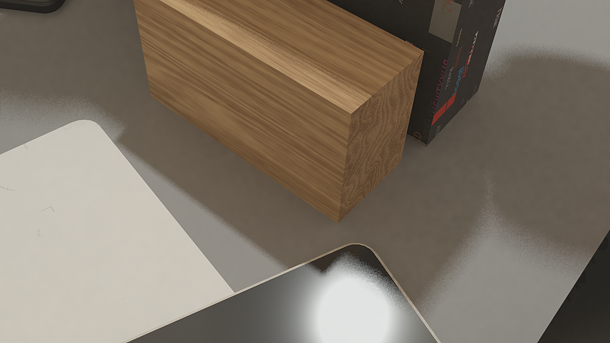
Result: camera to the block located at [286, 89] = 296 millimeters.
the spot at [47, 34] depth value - 420 millimeters.
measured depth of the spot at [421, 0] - 311 millimeters.
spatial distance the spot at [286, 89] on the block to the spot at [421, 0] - 76 millimeters.
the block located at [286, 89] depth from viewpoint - 296 millimeters.
